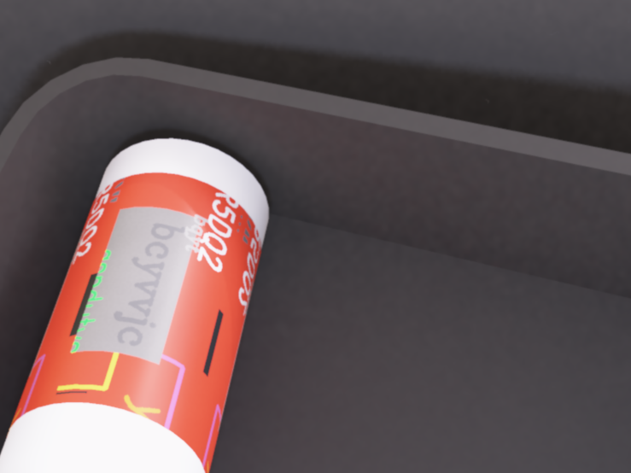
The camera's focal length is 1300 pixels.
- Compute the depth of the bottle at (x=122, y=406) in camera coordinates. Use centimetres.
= 33
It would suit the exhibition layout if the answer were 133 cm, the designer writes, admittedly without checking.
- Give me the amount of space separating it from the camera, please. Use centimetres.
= 33
